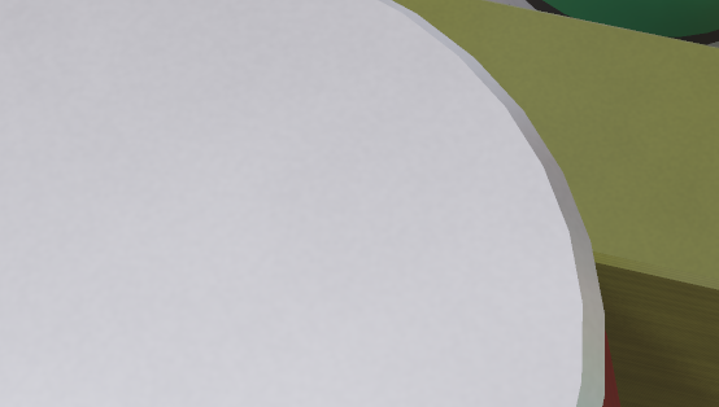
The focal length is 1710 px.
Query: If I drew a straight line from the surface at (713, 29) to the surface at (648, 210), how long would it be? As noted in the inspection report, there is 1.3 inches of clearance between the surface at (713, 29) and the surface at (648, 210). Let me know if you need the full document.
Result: 1.3 inches
